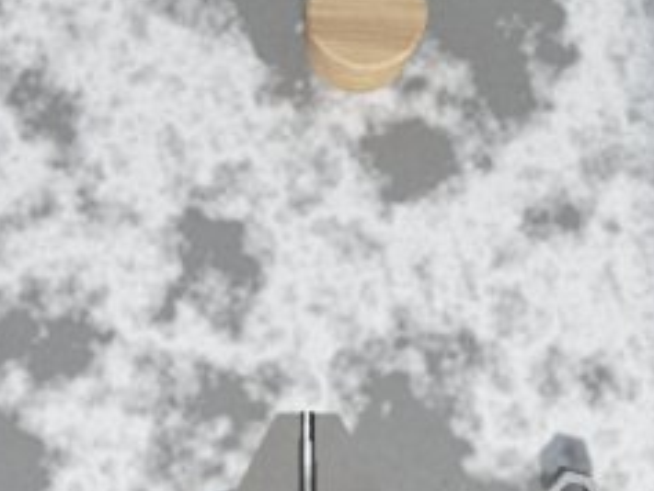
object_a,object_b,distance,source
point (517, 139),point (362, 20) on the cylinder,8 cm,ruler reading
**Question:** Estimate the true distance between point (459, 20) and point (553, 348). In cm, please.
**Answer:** 12

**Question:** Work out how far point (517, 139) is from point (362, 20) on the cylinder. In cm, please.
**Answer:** 8

